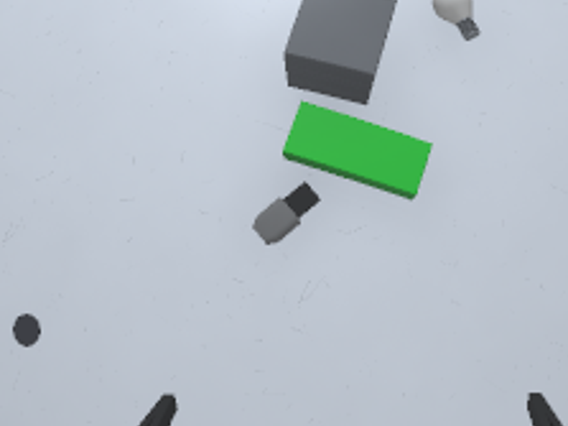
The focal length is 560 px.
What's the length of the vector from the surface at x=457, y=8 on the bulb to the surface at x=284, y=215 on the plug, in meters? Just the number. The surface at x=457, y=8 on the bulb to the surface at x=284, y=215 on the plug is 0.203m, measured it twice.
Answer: 0.203
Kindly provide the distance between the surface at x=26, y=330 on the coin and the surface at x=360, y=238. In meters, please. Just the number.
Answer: 0.267
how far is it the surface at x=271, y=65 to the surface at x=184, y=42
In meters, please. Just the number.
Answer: 0.073
